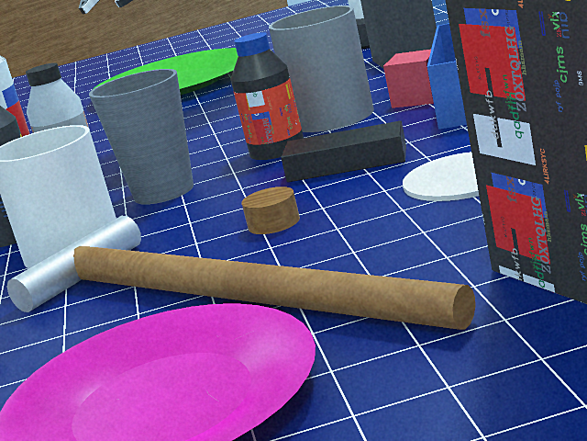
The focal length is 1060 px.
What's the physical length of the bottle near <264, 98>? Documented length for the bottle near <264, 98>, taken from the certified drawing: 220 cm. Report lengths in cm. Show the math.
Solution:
220 cm can't be right, so I'll go by the picture.
Distance ≈ 95.4 cm
Endpoints: (249, 35), (279, 156)
Apparent size = √((279 - 249)² + (156 - 35)²) = 125 px
True size = distance × apparent size / focal length = 95.4 × 125 / 1060 = 11.2 cm
